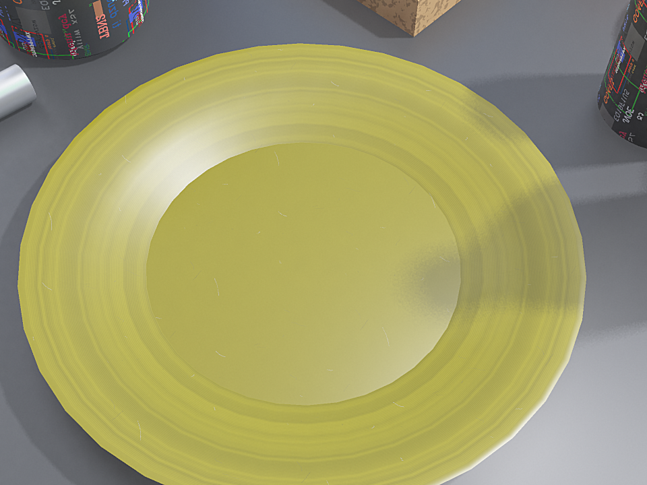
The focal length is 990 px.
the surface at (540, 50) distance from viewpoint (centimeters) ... 55
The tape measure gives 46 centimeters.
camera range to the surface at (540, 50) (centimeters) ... 46
